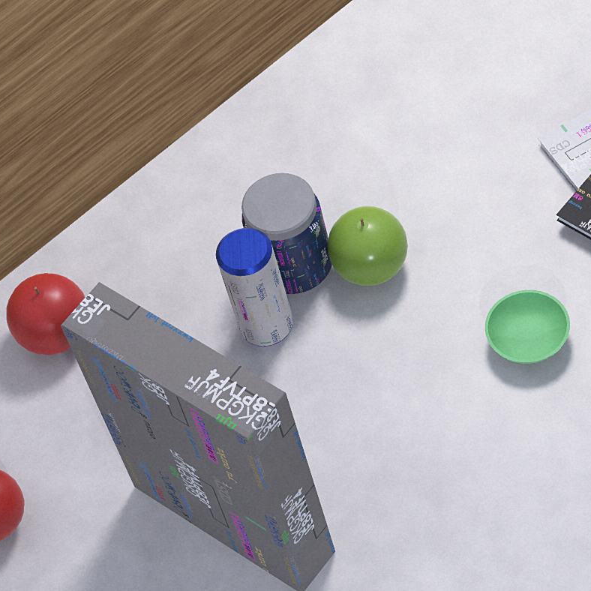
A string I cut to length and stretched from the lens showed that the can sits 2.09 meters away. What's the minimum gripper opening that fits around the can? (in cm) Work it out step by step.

Distance from the camera ~ 209.0 cm (your figure)
Edges: (228, 295), (281, 278)
Span in the image = sqrt((281 - 228)**2 + (295 - 278)**2) = 56 px
Focal length ~ 2240 px
True span = distance from the camera * span in the image / focal length = 209.0 * 56 / 2240 = 5.2 cm
